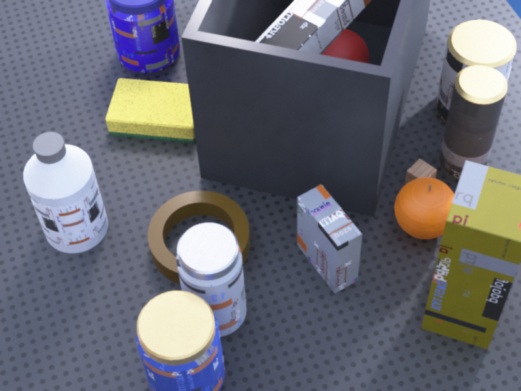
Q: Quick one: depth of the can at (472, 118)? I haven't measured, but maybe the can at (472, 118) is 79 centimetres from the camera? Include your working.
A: Physical span ≈ 5.2 cm
Opposite edges: (447, 116), (496, 128)
Span in the image = sqrt((496 - 447)^2 + (128 - 116)^2) = 50 px
Focal length ≈ 930 px
Depth = focal length * physical span / span in the image = 930 * 5.2 / 50 = 96.7 cm
